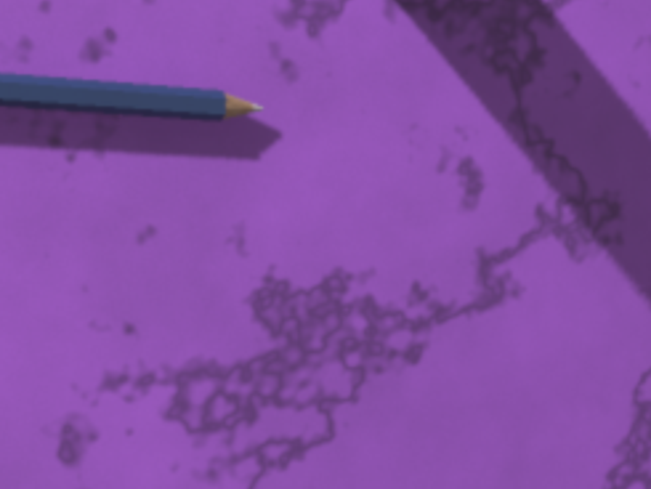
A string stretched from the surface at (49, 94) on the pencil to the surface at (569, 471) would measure 204 millimeters.
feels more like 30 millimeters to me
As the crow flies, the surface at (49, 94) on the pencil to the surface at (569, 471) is 204 millimeters.
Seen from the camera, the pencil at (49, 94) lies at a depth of 279 millimeters.
